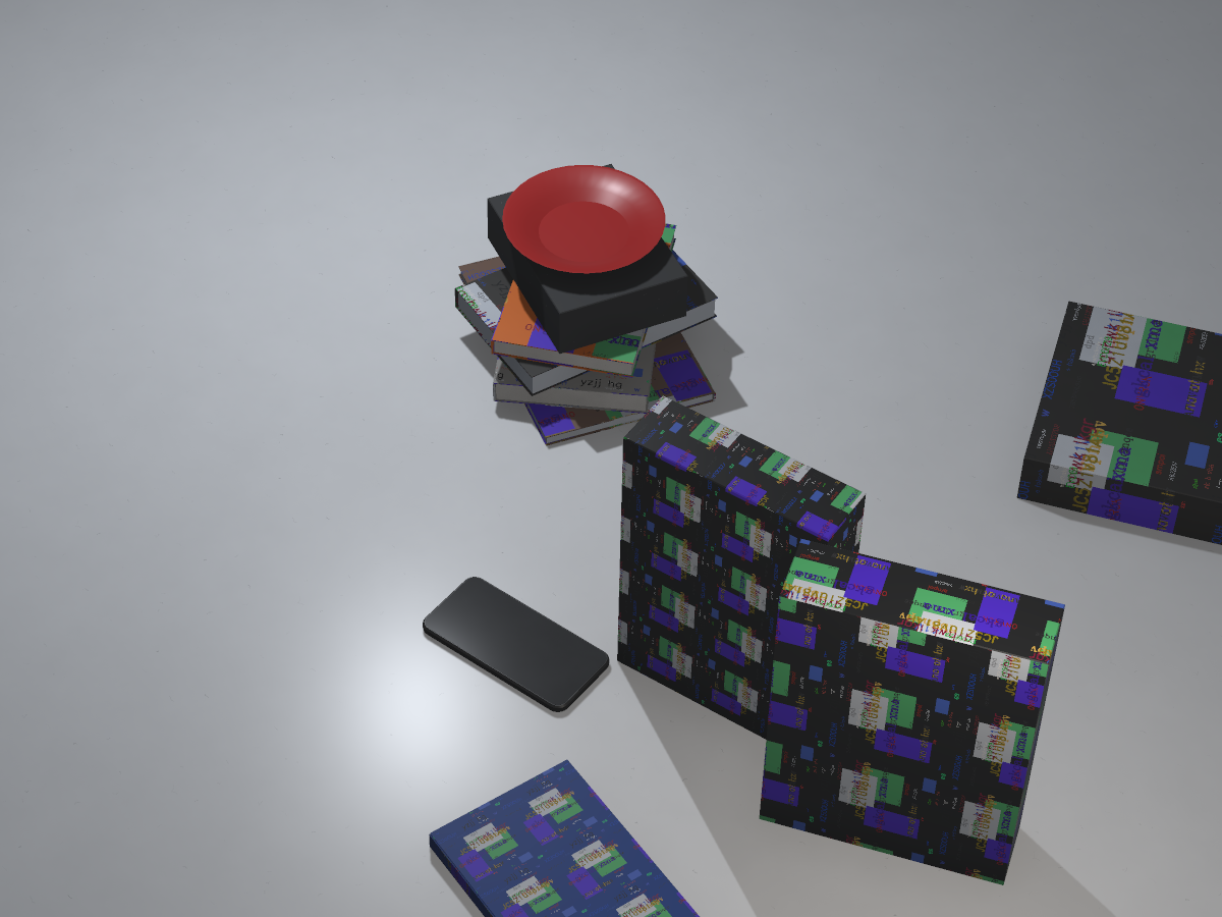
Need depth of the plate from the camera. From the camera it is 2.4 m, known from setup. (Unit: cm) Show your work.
Distance = 240.0 cm (given)
There's nothing to calculate: the depth is 240.0 cm.
